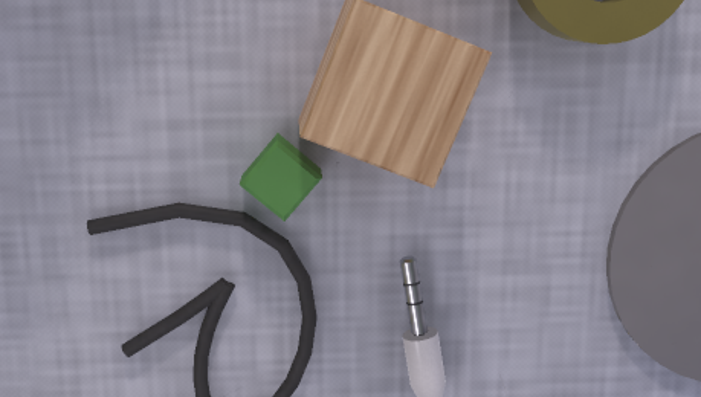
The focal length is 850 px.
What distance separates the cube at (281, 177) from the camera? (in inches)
11.4
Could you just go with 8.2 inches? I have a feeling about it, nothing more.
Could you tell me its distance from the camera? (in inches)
11.4
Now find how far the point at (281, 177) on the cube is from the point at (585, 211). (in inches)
4.5
